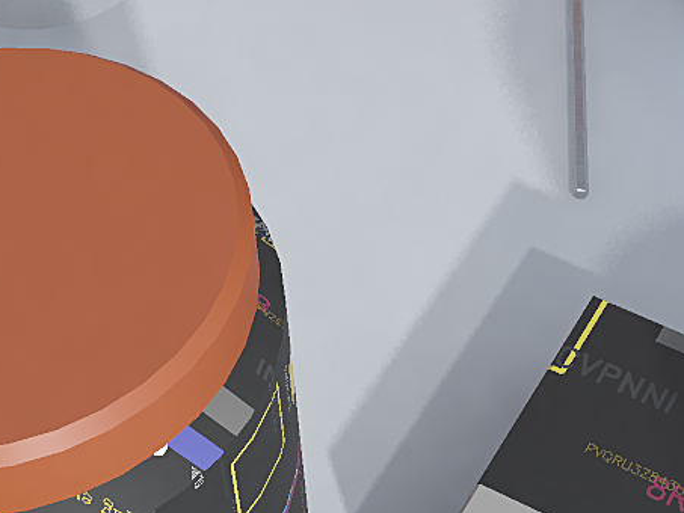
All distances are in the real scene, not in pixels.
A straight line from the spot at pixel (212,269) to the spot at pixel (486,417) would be 17 cm long.
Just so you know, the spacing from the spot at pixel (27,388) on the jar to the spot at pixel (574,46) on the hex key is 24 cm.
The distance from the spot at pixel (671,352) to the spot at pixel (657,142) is 8 cm.
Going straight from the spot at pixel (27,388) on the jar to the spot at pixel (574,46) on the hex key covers 24 cm.
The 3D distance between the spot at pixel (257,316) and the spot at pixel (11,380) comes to 4 cm.
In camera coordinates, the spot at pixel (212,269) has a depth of 24 cm.
